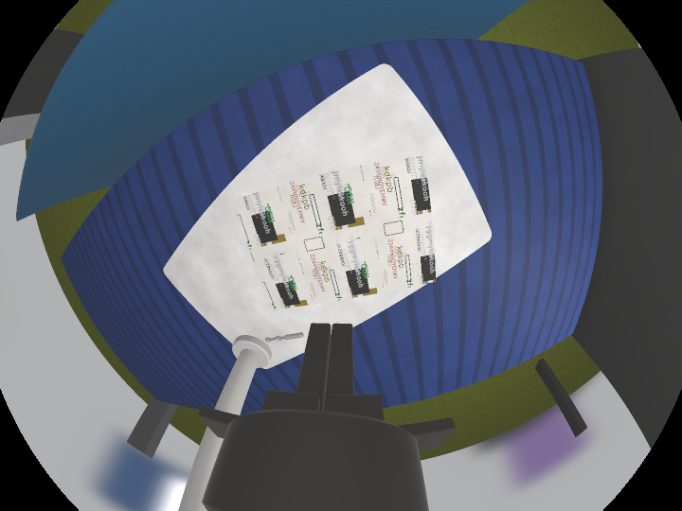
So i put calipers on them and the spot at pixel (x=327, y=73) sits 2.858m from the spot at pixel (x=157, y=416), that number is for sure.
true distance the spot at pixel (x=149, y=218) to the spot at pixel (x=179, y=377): 0.552m
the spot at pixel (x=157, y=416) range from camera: 1.347m
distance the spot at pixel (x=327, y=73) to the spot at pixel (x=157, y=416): 2.858m
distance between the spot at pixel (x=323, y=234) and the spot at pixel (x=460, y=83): 0.325m
